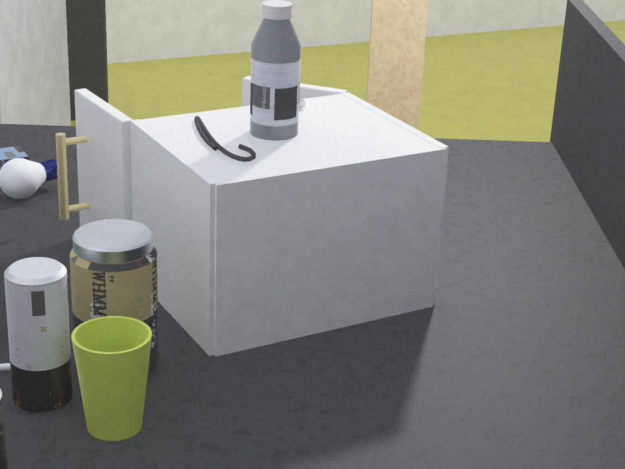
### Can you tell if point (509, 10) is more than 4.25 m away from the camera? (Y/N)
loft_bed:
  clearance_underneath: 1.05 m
Y

